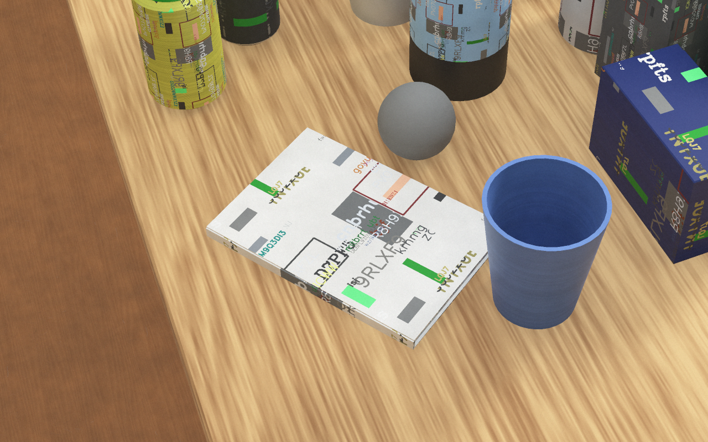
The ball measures 55 mm across.
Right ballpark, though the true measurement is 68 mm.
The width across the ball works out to 68 mm.
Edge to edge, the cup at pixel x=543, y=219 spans 91 mm.
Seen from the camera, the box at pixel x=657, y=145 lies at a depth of 1055 mm.
